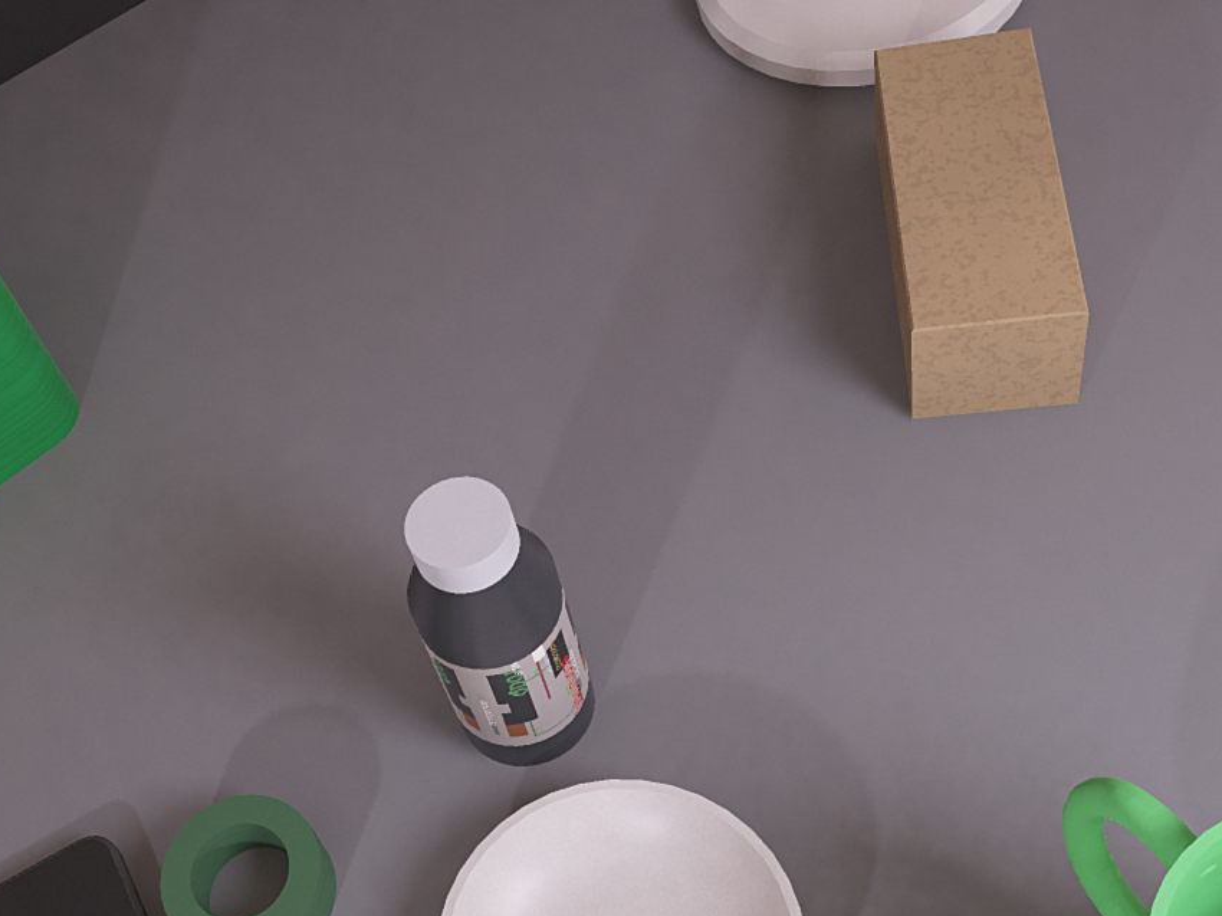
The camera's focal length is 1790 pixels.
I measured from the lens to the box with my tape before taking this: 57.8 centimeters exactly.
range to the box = 57.8 centimeters
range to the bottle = 50.2 centimeters
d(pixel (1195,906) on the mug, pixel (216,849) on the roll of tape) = 28.1 centimeters
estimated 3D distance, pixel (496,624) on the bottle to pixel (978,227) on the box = 21.7 centimeters
